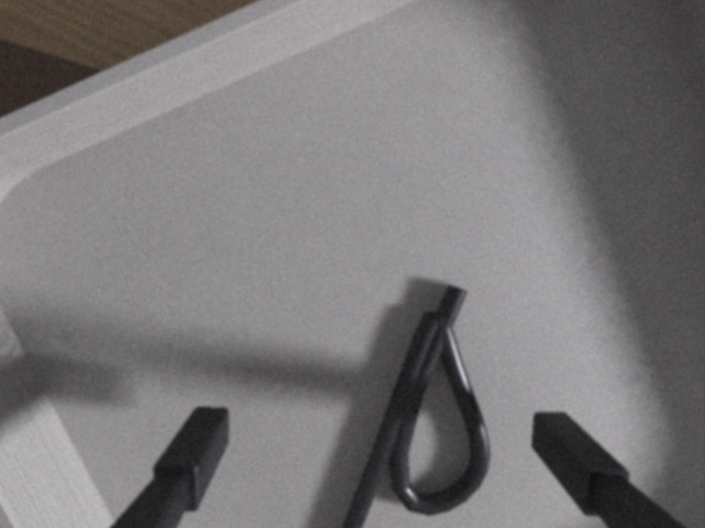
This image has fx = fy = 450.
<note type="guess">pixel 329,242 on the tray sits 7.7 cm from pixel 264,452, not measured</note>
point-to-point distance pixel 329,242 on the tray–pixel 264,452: 6.9 cm
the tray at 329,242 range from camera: 13.2 cm
